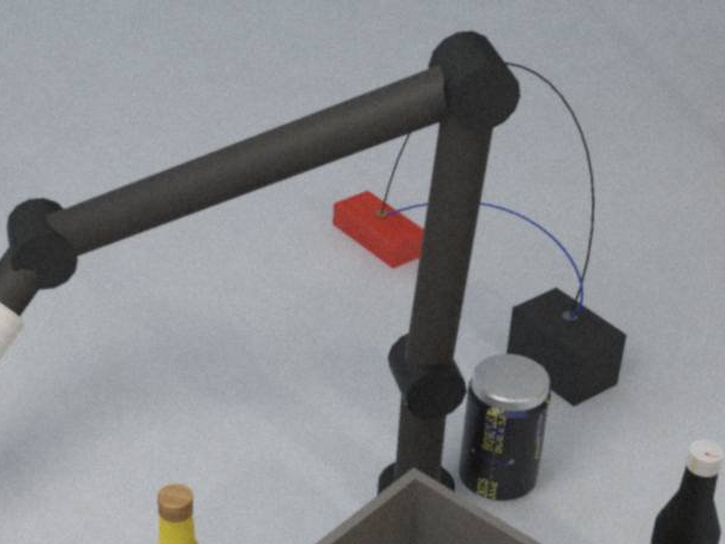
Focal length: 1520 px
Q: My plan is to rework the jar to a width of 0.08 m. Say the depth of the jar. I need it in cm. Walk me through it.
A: Actual size ≈ 8.4 cm
Endpoints: (463, 421), (544, 433)
Size in pixels = √((544 − 463)² + (433 − 421)²) = 82 px
Depth = focal length × actual size ÷ size in pixels = 1520 × 8.4 ÷ 82 = 155.7 cm
